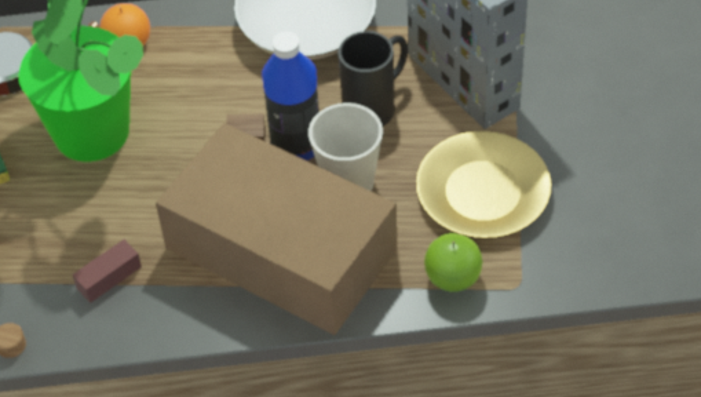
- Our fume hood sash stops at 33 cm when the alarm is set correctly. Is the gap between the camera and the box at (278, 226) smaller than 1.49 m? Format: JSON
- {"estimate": false}
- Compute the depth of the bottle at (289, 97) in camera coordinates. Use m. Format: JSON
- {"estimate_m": 1.83}
